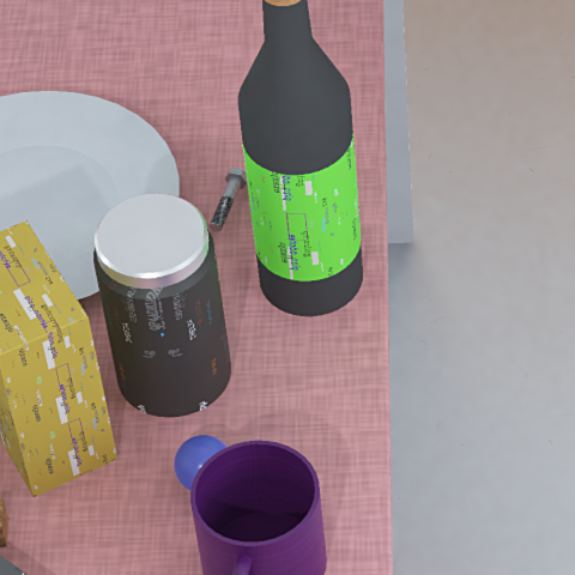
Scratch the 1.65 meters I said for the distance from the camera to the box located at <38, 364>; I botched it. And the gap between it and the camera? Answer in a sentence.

The range from the camera to the box located at <38, 364> is 1.56 meters.

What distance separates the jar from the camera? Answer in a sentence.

The distance between the lens and the jar is 1.6 meters.

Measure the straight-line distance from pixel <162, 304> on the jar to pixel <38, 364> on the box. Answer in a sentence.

The 3D distance between pixel <162, 304> on the jar and pixel <38, 364> on the box comes to 0.09 meters.

